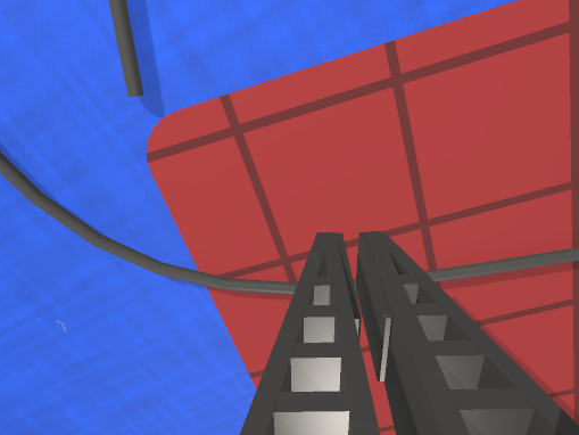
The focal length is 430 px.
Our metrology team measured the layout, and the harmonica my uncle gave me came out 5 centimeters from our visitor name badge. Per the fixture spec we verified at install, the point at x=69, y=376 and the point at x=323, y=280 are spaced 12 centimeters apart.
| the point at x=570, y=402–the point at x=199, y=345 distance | 14 centimeters. |
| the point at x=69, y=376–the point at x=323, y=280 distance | 12 centimeters. |
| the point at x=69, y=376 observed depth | 15 centimeters. |
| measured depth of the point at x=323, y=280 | 8 centimeters. |
